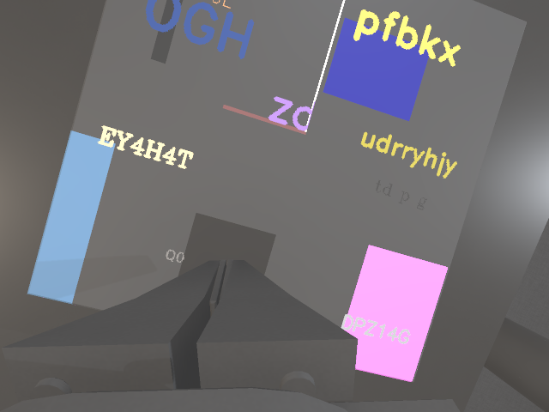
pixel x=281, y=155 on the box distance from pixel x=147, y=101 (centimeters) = 5
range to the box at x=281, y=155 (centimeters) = 12
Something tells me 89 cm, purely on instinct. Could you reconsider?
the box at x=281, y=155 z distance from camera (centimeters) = 12
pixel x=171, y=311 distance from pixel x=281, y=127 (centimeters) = 8
